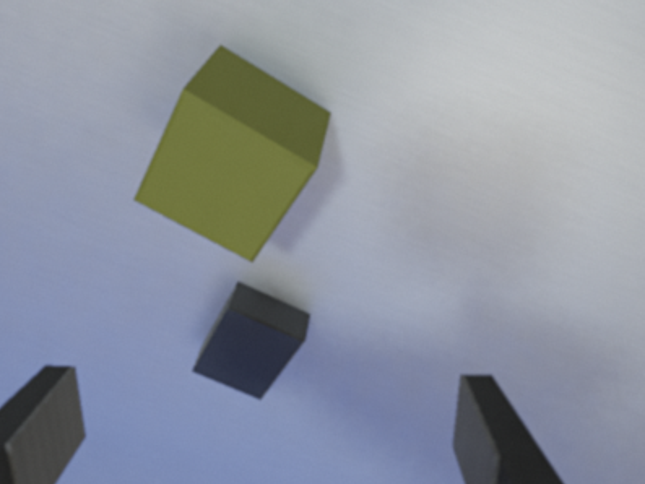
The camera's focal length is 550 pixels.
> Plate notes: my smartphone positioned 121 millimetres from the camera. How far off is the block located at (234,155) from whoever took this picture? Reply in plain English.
150 millimetres.
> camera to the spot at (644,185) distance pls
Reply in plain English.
Around 187 millimetres.
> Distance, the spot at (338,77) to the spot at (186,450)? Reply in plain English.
approx 236 millimetres
